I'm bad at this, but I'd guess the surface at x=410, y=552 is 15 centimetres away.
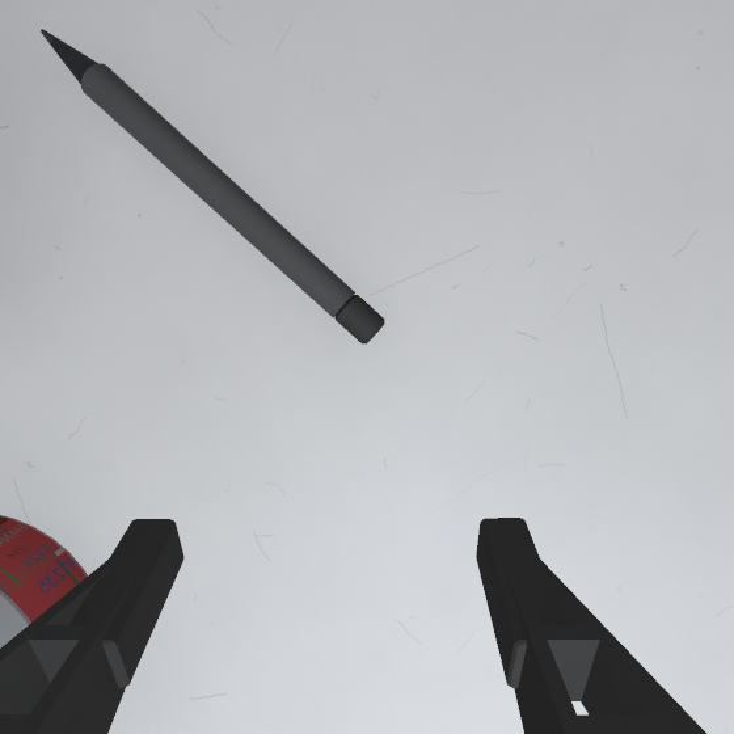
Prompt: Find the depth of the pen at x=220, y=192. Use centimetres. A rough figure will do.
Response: About 14 centimetres

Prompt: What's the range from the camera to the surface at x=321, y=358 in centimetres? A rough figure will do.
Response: About 16 centimetres

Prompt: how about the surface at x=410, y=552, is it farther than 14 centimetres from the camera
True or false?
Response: True

